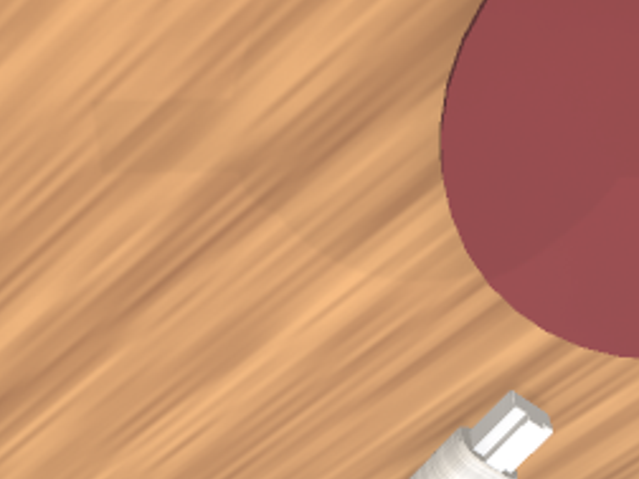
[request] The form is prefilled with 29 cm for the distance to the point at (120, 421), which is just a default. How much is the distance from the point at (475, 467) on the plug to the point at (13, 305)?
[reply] Roughly 10.8 cm.
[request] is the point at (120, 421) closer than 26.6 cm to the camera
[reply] Yes.
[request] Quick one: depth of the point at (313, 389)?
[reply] Roughly 20.4 cm.
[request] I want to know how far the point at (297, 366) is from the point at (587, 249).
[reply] Roughly 6.9 cm.
